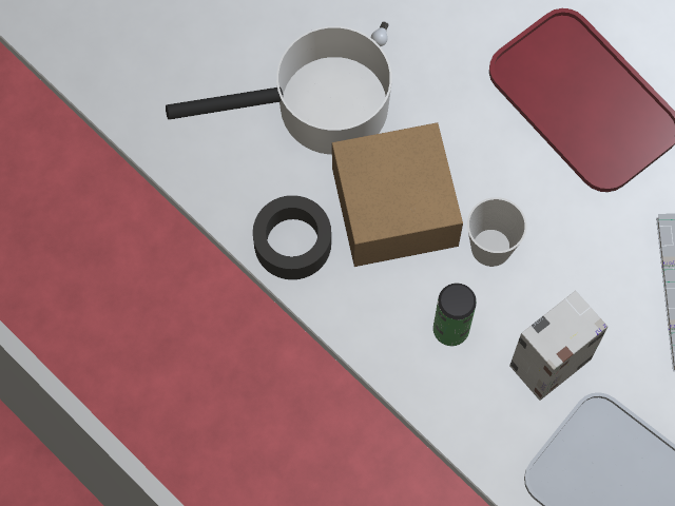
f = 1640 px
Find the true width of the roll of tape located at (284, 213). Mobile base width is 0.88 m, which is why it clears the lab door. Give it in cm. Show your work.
Depth: about 238.2 cm
Opposite edges: (253, 237), (330, 237)
Apparent span = 330 - 253 = 77 px
Physical span = depth * apparent span / focal length = 238.2 * 77 / 1640 = 11.2 cm
